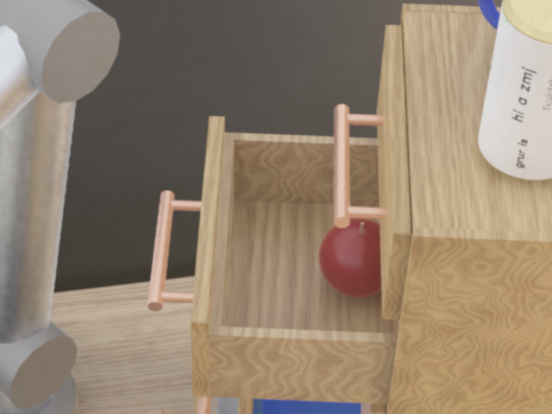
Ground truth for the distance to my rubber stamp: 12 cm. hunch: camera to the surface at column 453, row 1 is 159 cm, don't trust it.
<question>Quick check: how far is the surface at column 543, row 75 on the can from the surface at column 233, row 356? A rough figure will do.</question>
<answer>They're about 30 cm apart.</answer>
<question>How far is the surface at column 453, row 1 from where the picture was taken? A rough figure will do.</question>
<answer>Somewhere near 145 cm.</answer>
